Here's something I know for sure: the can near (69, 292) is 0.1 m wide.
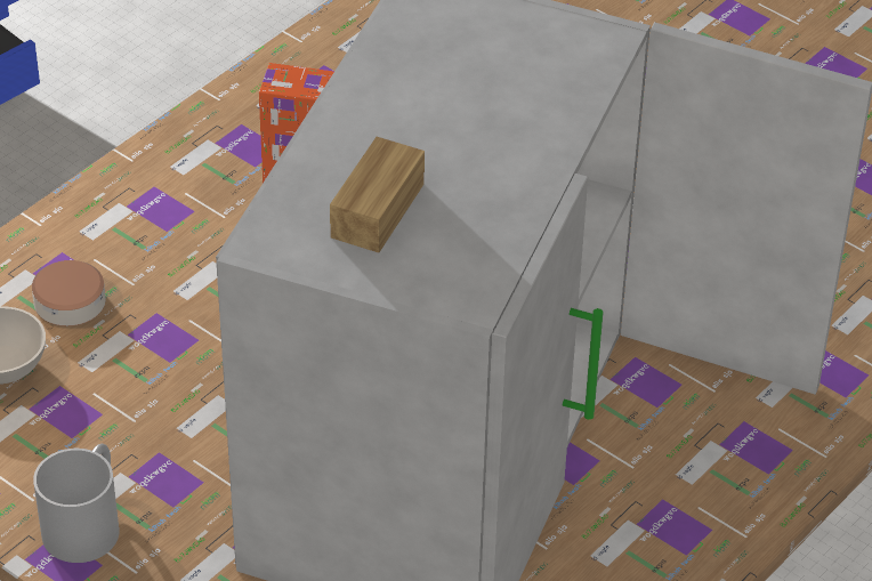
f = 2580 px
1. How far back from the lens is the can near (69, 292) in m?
The depth is 3.71 m.
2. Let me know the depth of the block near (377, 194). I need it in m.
3.03 m.
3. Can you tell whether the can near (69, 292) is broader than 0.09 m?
Yes.
